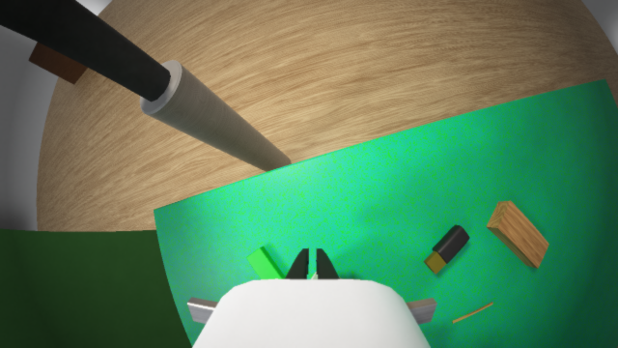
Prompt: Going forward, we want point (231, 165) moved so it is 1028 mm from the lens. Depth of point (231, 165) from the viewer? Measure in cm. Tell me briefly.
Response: Somewhere near 89.2 cm.

